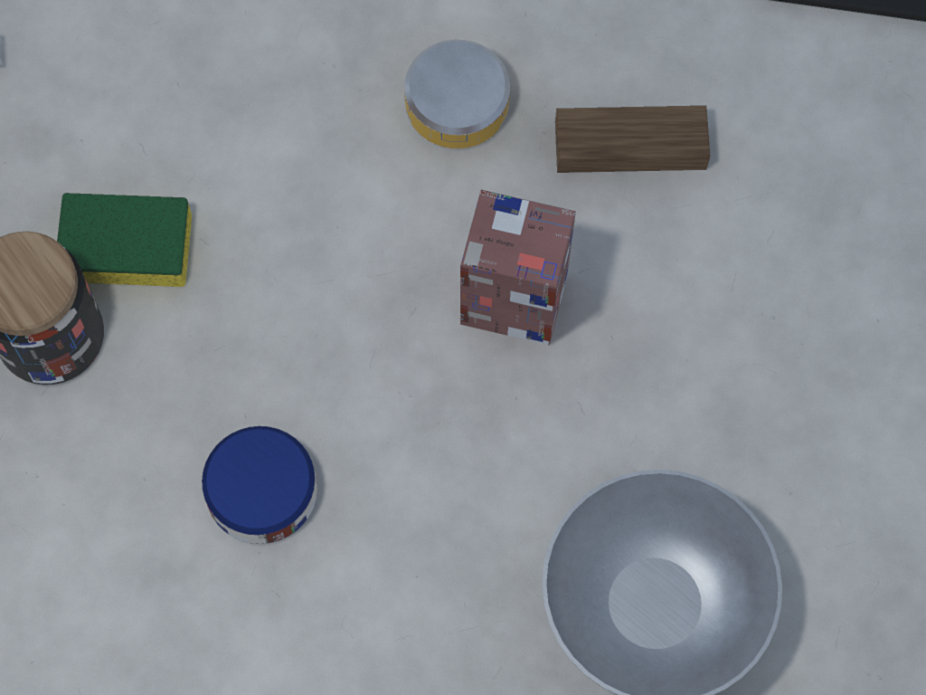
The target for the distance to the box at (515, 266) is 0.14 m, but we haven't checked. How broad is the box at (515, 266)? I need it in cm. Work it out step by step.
Distance ≈ 155.1 cm
Endpoints: (463, 255), (566, 279)
Size in pixels = √((566 − 463)² + (279 − 255)²) = 106 px
Focal length ≈ 2110 px
Physical size = distance × size in pixels / focal length = 155.1 × 106 / 2110 = 7.8 cm
